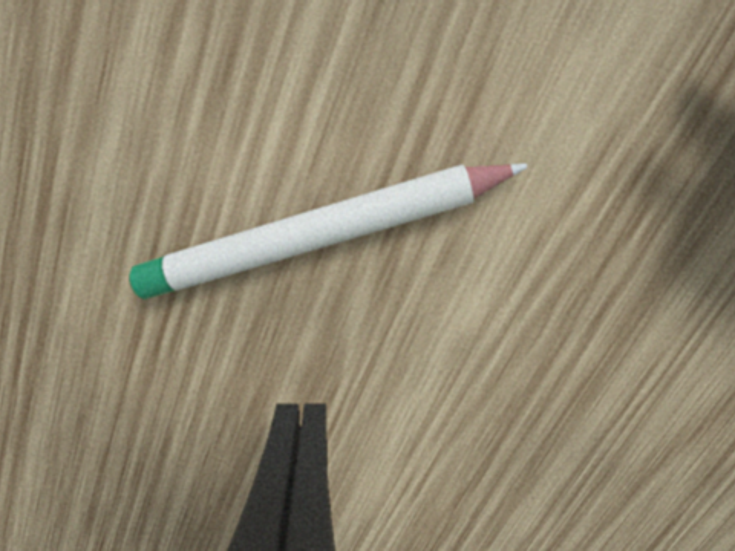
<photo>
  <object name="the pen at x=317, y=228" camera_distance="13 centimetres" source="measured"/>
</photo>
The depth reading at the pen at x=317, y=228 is 13 centimetres.
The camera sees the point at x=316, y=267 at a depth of 14 centimetres.
